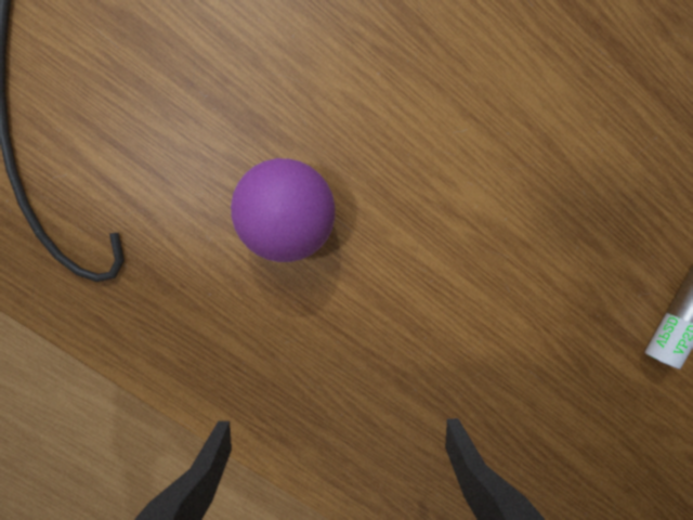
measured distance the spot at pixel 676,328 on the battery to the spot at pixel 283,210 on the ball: 265 mm
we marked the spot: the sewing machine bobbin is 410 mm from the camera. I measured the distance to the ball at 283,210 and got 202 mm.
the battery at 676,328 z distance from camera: 272 mm
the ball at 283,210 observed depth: 202 mm
